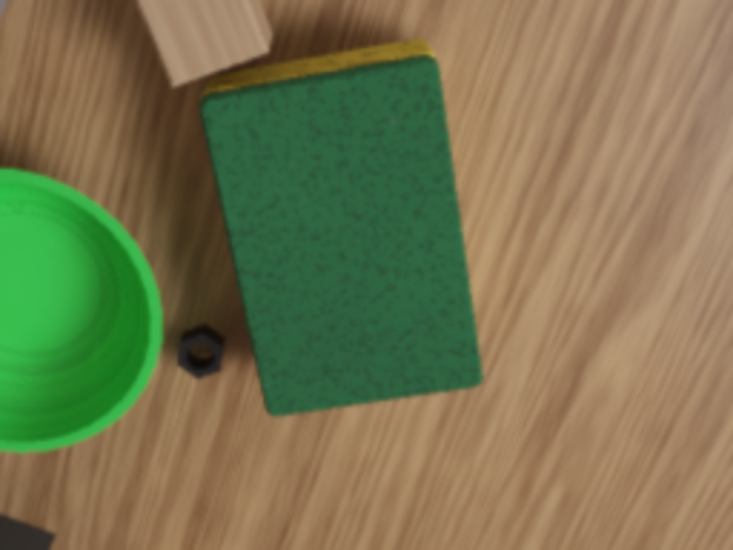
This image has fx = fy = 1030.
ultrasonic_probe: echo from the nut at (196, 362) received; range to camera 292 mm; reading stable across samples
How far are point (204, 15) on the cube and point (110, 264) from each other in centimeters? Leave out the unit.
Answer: 7.9
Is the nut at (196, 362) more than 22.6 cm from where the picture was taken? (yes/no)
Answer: Yes.
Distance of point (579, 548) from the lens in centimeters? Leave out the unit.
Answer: 32.7
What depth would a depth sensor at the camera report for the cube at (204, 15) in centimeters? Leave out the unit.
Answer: 23.1
